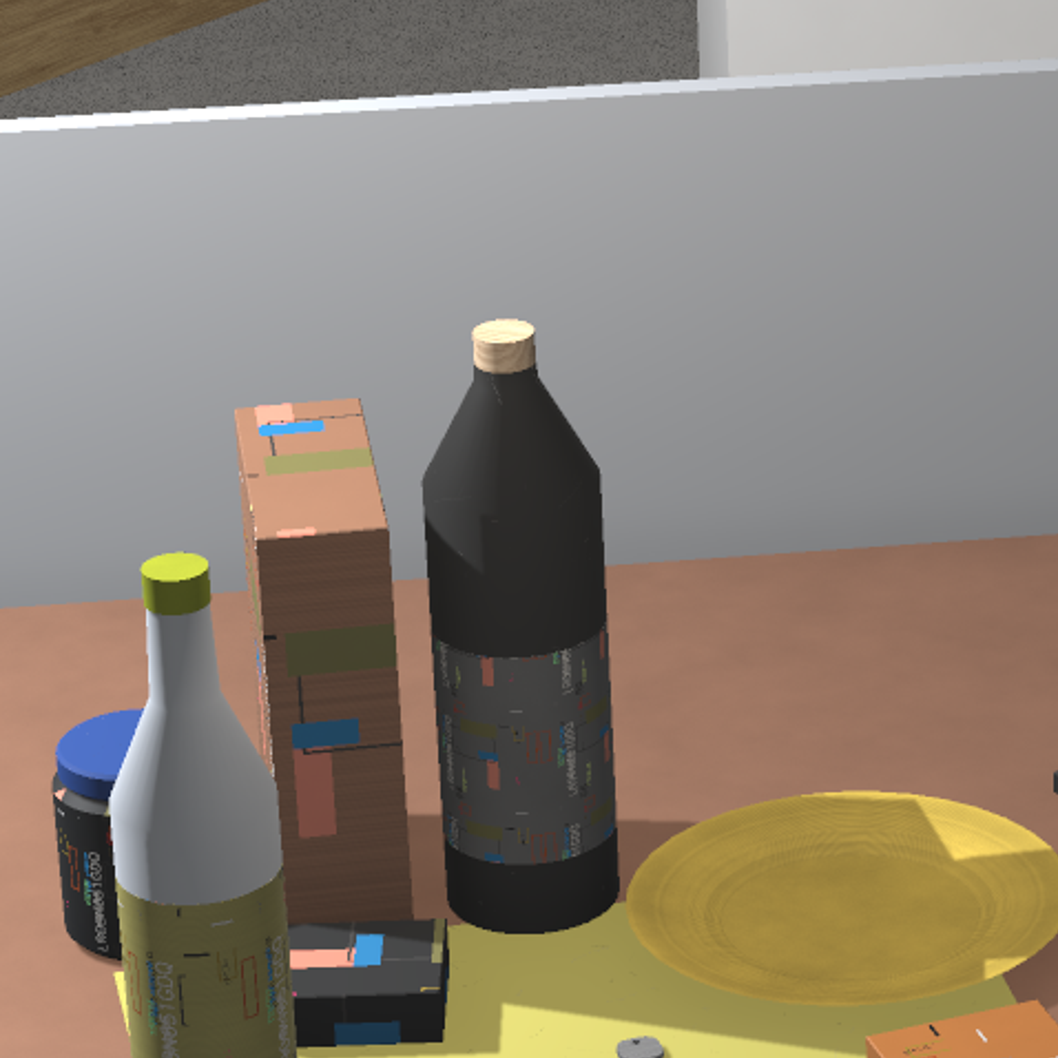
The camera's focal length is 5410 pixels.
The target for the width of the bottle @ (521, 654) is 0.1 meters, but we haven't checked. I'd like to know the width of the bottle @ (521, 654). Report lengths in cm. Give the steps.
Distance ≈ 268.1 cm
Edge pixels: (431, 630), (608, 622)
Size in the image = √((608 - 431)² + (630 - 622)²) = 177 px
Actual size = distance · size in the image / focal length = 268.1 · 177 / 5410 = 8.8 cm
